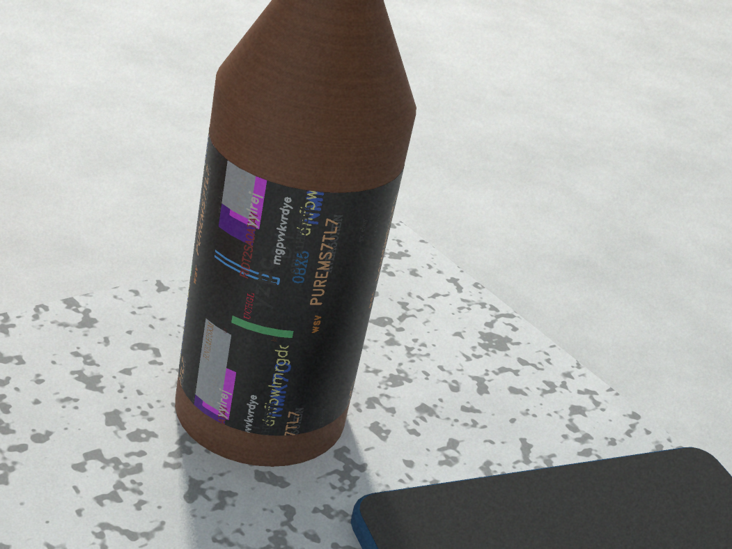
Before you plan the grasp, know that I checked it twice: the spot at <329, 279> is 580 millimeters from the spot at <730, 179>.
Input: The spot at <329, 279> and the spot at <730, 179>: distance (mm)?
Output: 580
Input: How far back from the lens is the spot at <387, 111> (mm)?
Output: 488
